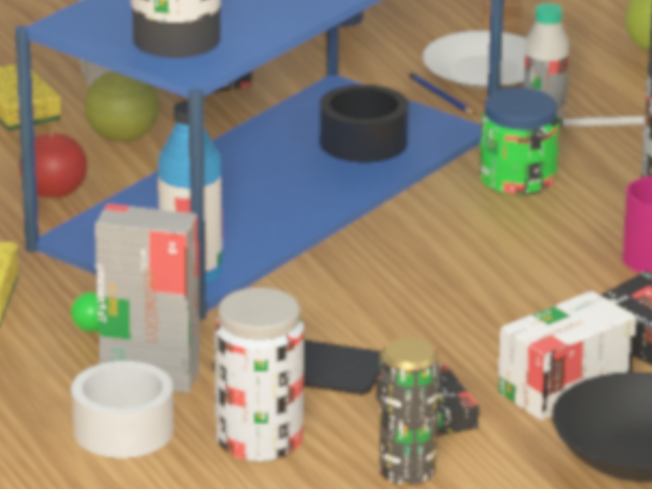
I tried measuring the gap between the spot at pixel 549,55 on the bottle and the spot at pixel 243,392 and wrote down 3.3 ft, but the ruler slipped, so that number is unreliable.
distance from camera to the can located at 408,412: 9.5 ft
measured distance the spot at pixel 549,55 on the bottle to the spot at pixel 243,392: 2.6 ft
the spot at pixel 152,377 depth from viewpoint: 9.9 ft
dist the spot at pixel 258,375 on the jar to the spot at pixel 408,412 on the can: 0.5 ft
